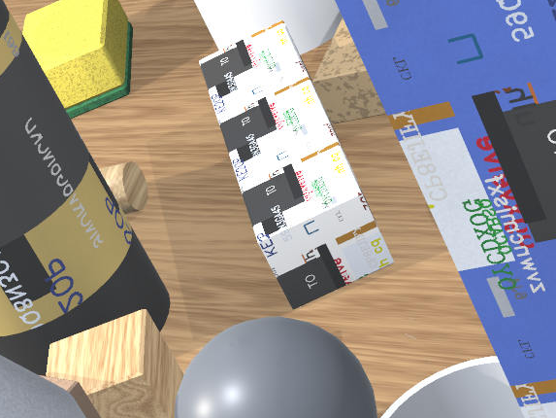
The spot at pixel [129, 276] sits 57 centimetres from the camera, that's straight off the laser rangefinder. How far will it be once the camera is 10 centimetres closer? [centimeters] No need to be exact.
Going by the figure you gave, it's 47 centimetres.
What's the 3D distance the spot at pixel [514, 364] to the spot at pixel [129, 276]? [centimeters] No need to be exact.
The Euclidean distance from the spot at pixel [514, 364] to the spot at pixel [129, 276] measures 27 centimetres.
